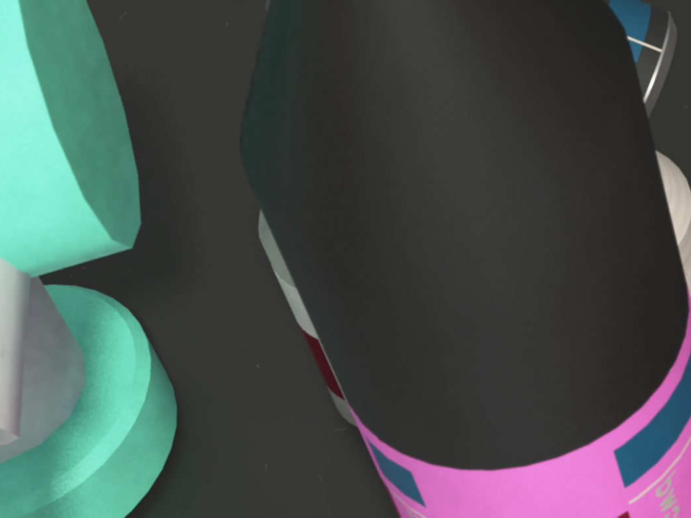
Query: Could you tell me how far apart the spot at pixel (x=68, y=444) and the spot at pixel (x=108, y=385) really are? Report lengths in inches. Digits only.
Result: 1
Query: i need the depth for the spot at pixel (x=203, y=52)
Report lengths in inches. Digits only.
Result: 33.2
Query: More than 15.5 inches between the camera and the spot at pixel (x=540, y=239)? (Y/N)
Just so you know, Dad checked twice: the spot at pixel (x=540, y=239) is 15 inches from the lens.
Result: N
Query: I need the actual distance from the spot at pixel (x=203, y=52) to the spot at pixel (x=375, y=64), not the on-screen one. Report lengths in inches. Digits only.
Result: 17.1
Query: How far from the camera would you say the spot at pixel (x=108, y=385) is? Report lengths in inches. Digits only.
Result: 25
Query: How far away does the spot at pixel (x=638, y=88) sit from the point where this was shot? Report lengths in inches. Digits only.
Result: 15.7
